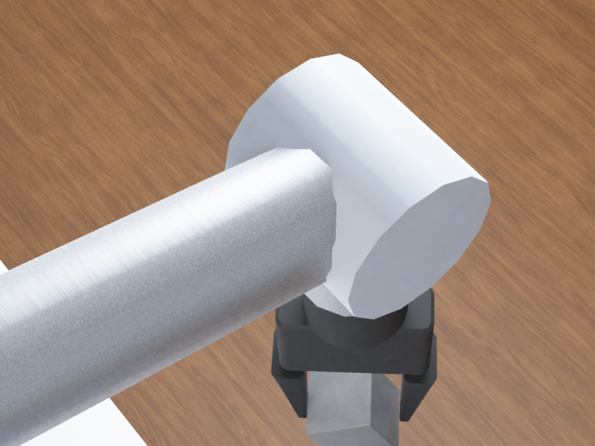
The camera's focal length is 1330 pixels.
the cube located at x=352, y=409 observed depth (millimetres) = 836
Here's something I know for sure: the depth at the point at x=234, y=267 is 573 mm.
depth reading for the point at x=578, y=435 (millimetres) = 1981
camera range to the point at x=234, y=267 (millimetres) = 573
